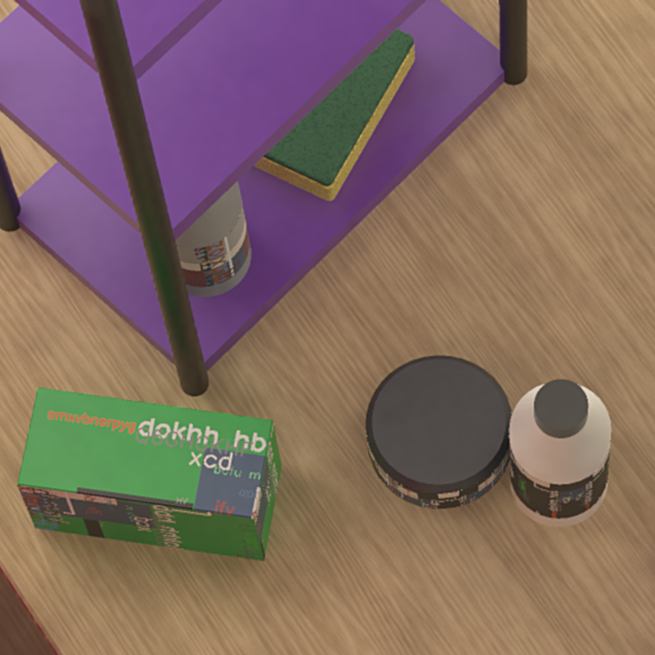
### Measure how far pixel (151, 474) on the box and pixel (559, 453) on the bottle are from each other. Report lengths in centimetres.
In the real scene, pixel (151, 474) on the box and pixel (559, 453) on the bottle are separated by 23 centimetres, point to point.

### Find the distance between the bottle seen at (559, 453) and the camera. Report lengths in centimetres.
Seen from the camera, the bottle seen at (559, 453) lies at a depth of 186 centimetres.

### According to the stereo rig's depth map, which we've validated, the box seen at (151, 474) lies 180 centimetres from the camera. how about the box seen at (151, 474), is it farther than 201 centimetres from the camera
No.

